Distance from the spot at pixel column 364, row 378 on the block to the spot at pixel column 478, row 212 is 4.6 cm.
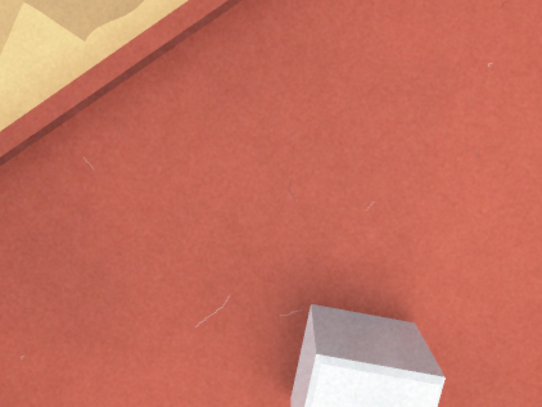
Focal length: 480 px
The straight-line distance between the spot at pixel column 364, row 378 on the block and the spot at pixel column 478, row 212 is 4.6 cm.
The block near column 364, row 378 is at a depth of 9 cm.
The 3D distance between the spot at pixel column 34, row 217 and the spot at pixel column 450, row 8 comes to 10.3 cm.
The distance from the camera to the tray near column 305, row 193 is 10.8 cm.
